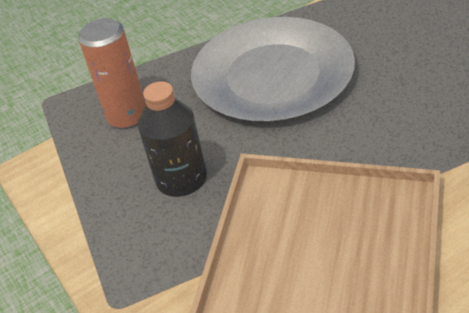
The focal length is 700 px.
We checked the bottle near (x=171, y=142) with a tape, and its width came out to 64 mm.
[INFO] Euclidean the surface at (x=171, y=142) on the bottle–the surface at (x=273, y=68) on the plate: 271 mm
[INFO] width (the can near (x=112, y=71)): 57 mm
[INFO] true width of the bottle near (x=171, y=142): 64 mm
